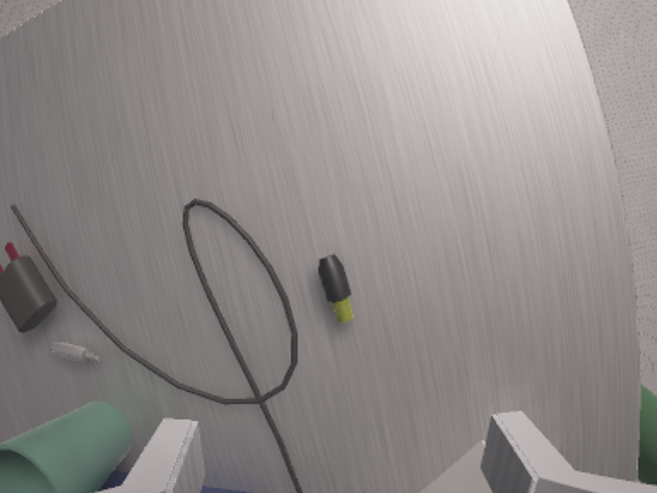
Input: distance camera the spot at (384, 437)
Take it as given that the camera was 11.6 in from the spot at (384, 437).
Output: That's 11.6 in.
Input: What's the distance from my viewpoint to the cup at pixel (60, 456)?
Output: It's 9.3 in away.
